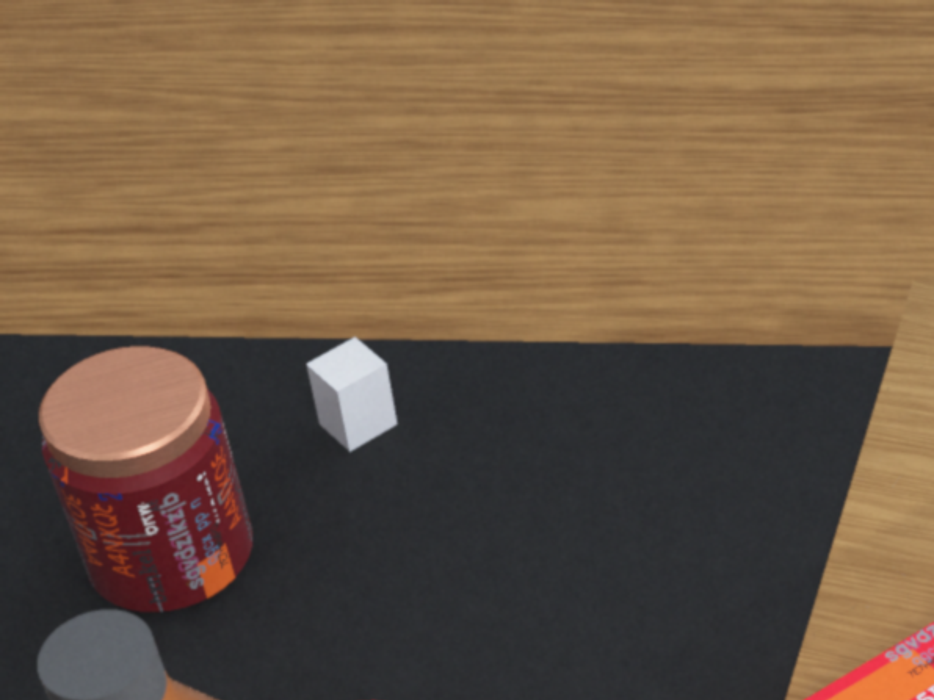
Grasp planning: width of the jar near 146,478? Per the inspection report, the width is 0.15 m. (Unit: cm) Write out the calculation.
Actual size ≈ 15.0 cm (given)
So the width is 15.0 cm.
